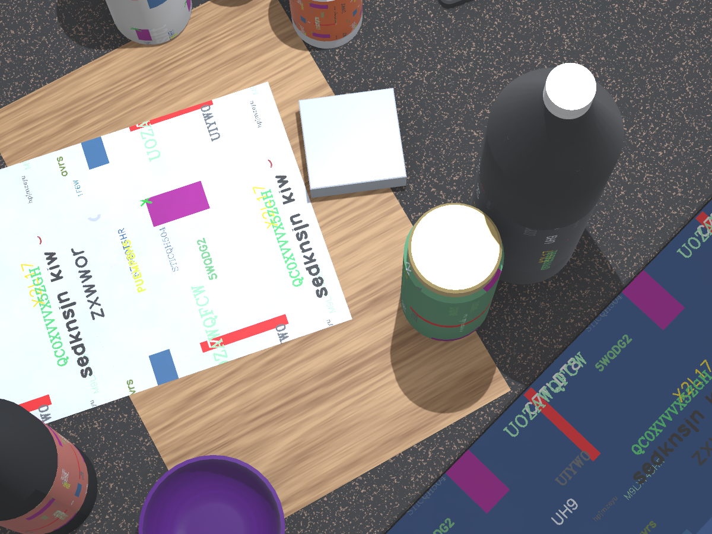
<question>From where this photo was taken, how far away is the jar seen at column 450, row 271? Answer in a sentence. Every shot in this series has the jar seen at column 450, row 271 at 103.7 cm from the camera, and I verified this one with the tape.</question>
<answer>The jar seen at column 450, row 271 sits 103.7 cm from the camera.</answer>
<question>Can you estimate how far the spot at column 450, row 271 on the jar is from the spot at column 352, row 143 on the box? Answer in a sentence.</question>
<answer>Measured point to point, the spot at column 352, row 143 on the box and the spot at column 450, row 271 on the jar are 20.1 cm apart.</answer>
